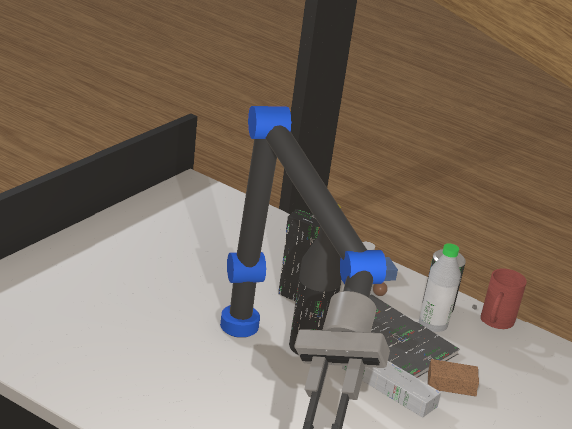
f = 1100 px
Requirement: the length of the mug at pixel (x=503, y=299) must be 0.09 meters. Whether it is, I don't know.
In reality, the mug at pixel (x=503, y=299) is 0.07 meters wide.
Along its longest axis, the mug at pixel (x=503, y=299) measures 0.12 meters.
